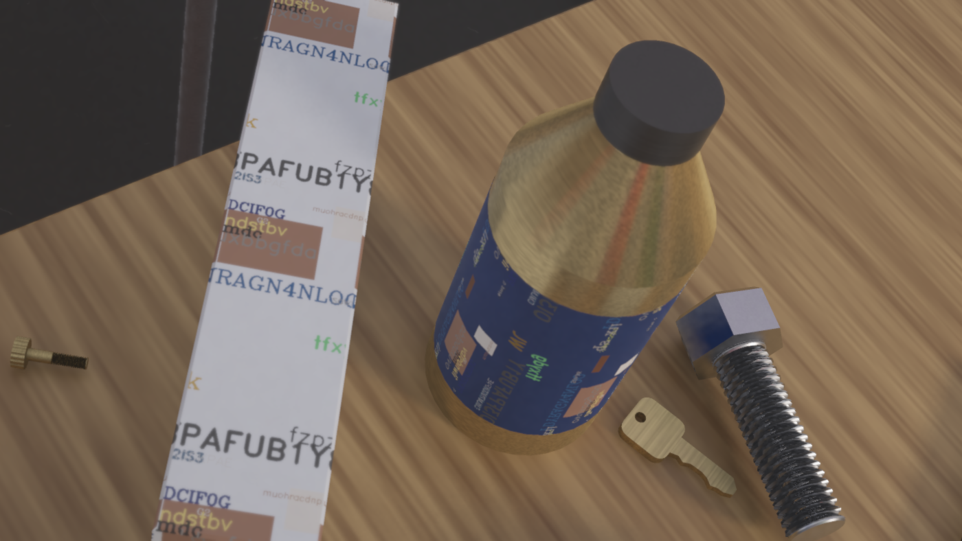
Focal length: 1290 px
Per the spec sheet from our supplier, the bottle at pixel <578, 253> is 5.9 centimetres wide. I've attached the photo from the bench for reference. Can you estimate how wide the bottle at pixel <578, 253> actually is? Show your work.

Physical size = 5.9 cm (from the question)
So the width is 5.9 cm.
